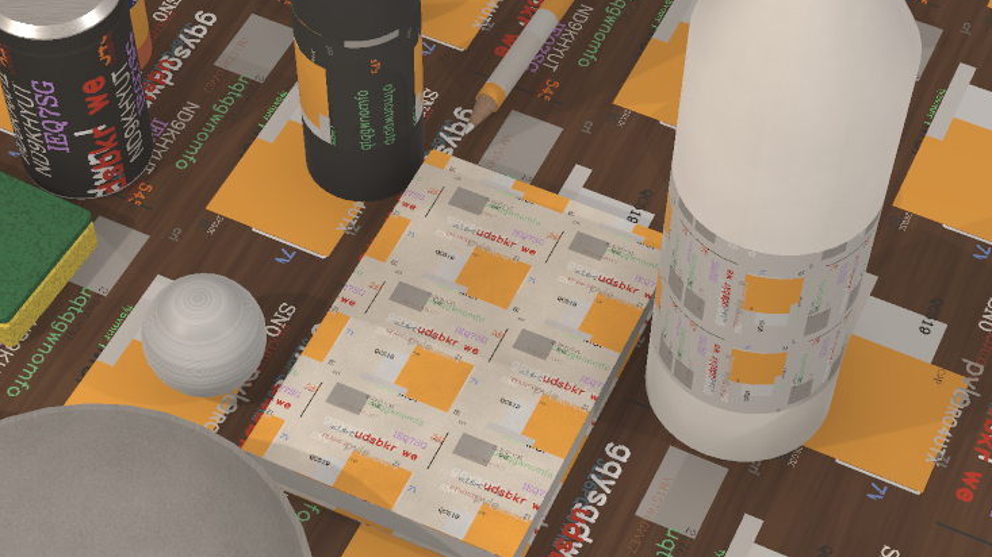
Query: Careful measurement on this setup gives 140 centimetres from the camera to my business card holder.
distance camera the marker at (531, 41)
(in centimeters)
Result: around 108.1 centimetres
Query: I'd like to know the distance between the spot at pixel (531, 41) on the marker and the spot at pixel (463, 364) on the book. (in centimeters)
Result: around 21.4 centimetres
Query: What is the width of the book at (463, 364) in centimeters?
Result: around 13.7 centimetres
